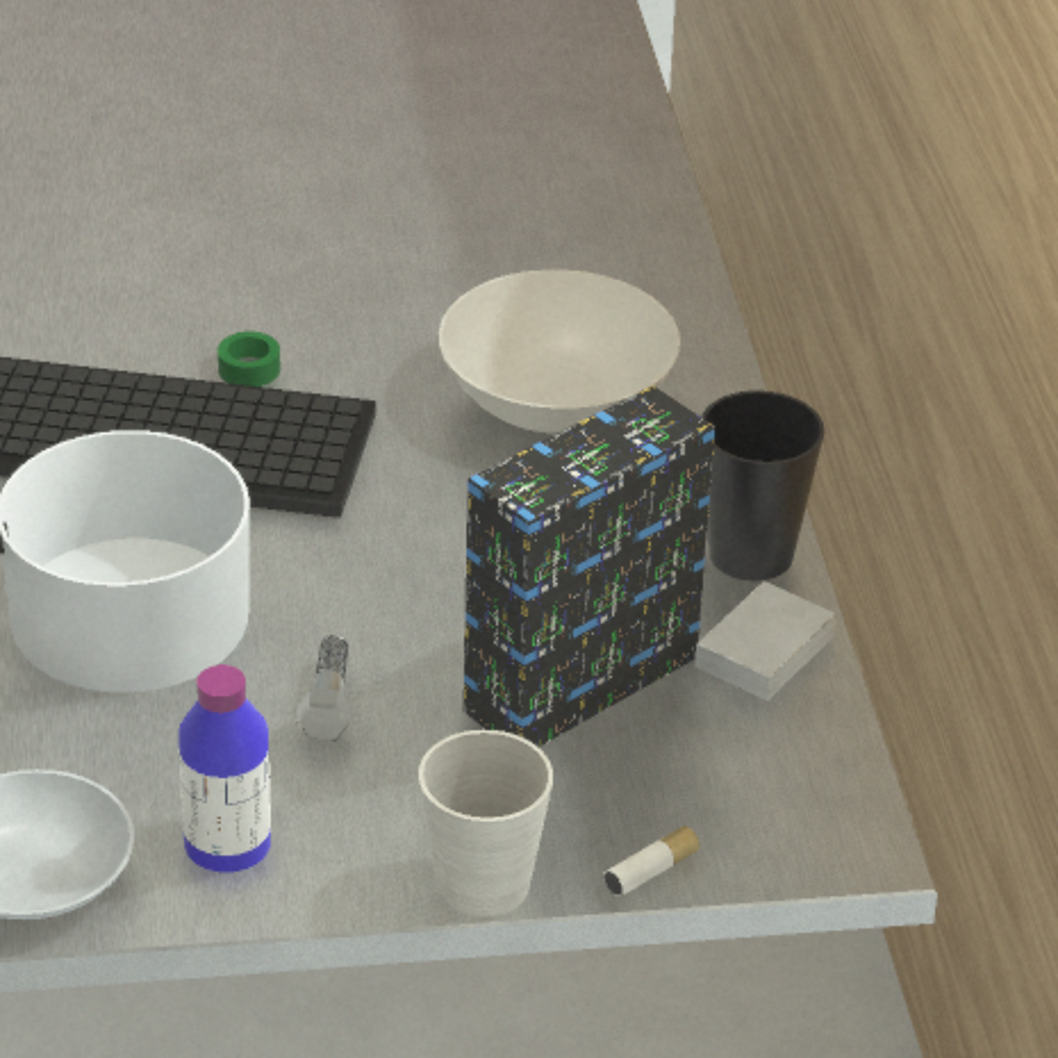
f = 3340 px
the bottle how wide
0.05 m
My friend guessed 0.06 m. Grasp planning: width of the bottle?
0.05 m
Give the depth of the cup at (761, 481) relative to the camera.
2.26 m
